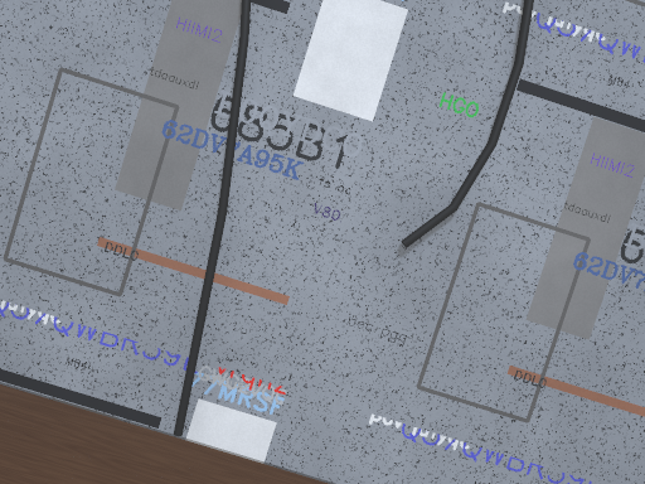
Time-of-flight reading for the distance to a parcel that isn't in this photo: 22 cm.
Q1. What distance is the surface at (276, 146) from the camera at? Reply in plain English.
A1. Measured from the camera, the surface at (276, 146) is 21.3 cm away.

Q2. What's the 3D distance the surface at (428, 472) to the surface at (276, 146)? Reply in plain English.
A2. The 3D distance between the surface at (428, 472) and the surface at (276, 146) comes to 16.1 cm.

